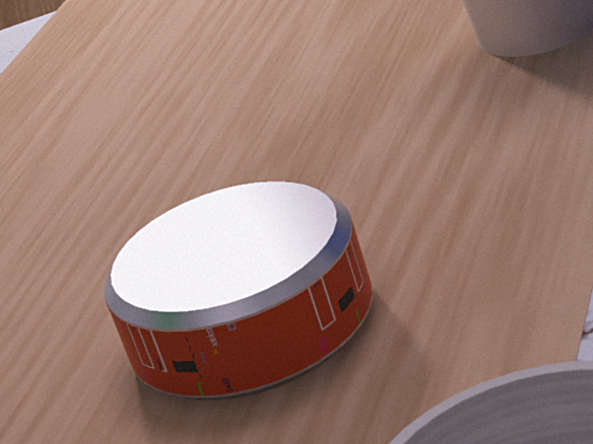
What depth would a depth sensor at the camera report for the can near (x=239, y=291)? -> about 51.1 centimetres
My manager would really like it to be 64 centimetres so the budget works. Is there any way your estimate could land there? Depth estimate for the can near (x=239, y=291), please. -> about 51.1 centimetres
